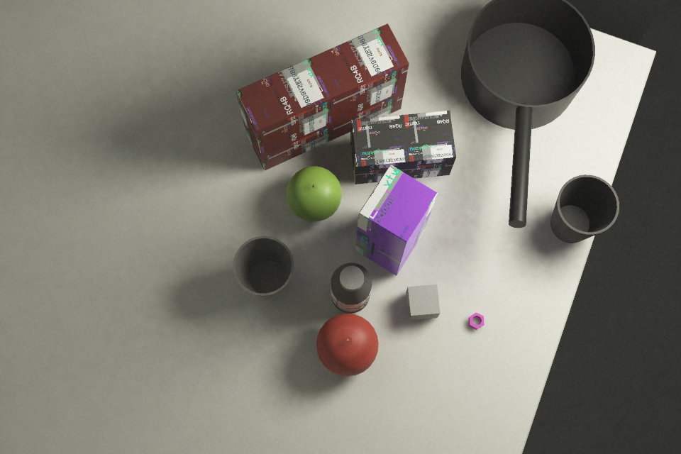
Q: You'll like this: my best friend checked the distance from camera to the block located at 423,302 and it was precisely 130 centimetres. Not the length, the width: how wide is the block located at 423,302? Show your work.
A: Depth: about 130.0 cm (from the question)
Endpoints: (407, 303), (438, 300)
Size in the image = sqrt((438 - 407)^2 + (303 - 300)^2) = 31 px
Focal length: about 1010 px
True size = depth * size in the image / focal length = 130.0 * 31 / 1010 = 4.0 cm
